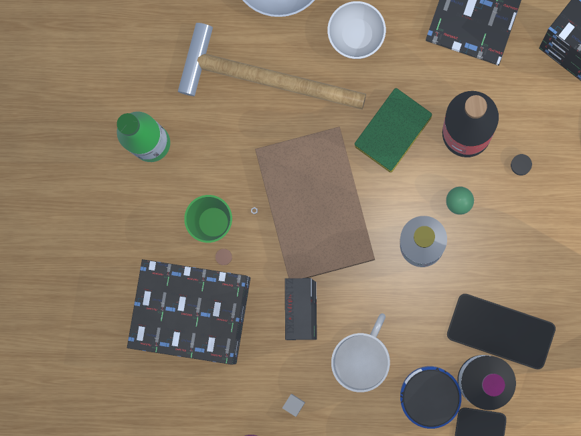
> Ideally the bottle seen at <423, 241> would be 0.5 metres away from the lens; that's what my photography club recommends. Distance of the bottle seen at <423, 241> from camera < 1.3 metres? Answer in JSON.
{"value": false}
